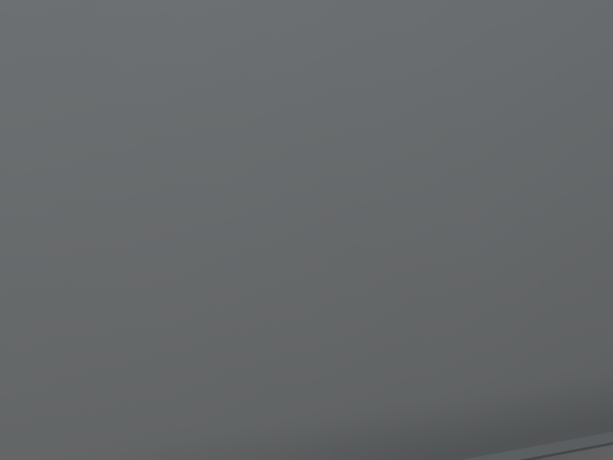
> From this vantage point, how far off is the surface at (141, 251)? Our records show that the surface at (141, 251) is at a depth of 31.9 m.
31.9 m can't be right. It looks like about 31.9 cm.
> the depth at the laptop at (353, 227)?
34.2 cm
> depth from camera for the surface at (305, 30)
29.3 cm
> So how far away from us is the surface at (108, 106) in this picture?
28.7 cm
